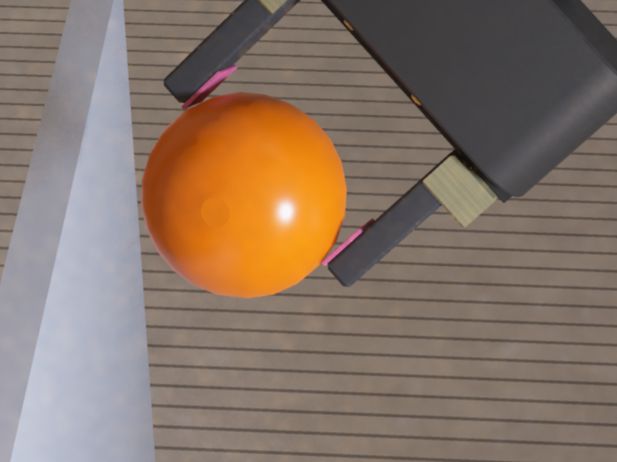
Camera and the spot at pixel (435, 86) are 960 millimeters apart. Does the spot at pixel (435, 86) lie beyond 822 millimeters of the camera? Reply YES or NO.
YES
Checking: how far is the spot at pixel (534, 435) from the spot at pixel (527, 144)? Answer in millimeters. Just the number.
1657
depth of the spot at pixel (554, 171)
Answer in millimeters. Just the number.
2964
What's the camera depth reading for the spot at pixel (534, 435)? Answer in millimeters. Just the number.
2577
